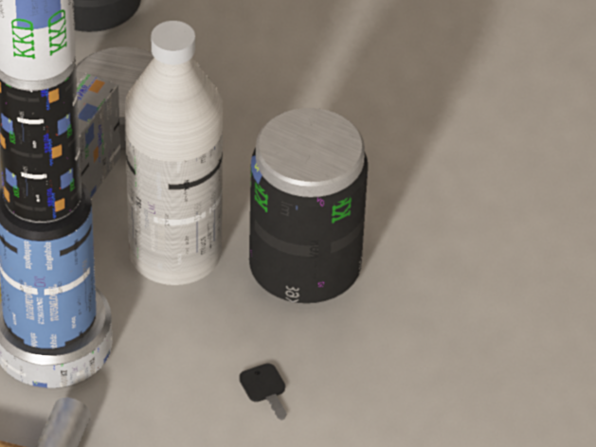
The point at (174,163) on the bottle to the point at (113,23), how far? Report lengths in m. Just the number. 0.3
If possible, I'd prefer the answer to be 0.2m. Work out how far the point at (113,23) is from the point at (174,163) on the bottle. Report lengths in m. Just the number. 0.3
